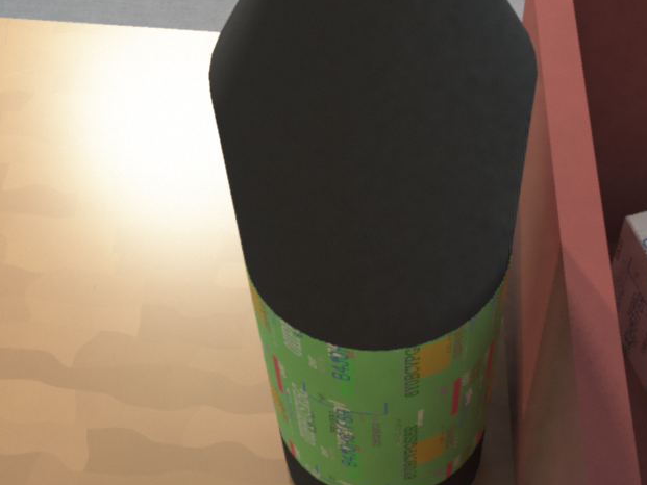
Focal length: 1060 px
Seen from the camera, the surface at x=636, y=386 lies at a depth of 47.7cm.
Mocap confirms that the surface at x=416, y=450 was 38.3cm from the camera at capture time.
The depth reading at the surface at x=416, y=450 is 38.3cm.
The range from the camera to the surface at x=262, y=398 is 48.8cm.
